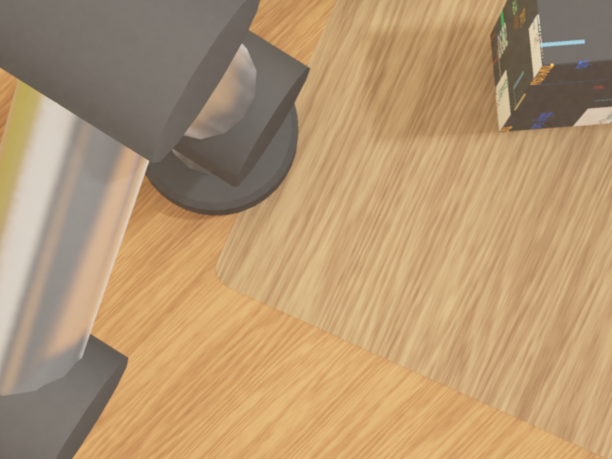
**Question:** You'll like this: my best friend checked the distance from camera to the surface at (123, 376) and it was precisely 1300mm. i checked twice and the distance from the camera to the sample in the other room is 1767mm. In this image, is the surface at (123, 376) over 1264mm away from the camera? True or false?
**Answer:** true

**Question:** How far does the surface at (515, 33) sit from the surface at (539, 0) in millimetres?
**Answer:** roughly 95mm

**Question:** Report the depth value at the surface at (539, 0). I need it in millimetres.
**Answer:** roughly 1109mm

